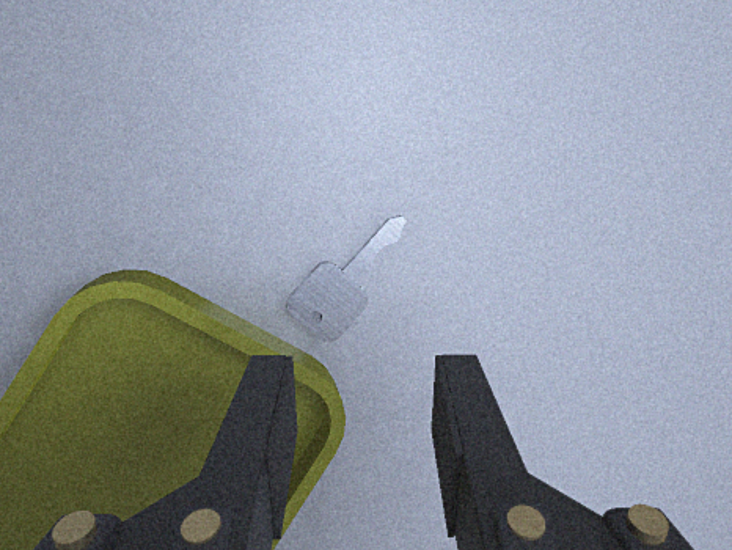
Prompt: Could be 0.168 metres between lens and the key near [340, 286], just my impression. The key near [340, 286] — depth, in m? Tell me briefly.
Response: Around 0.157 metres.

